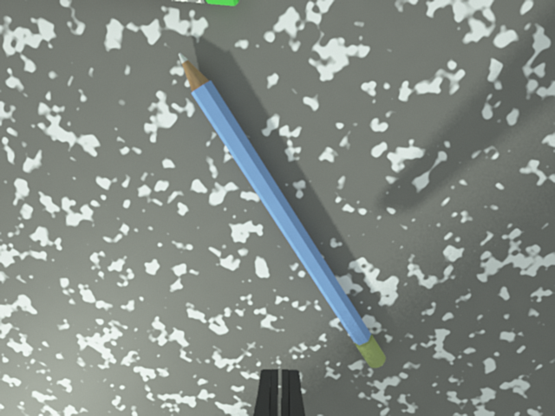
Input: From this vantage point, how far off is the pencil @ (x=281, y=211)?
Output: 149 millimetres
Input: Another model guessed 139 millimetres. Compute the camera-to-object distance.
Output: 149 millimetres
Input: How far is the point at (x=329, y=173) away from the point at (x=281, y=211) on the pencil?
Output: 22 millimetres
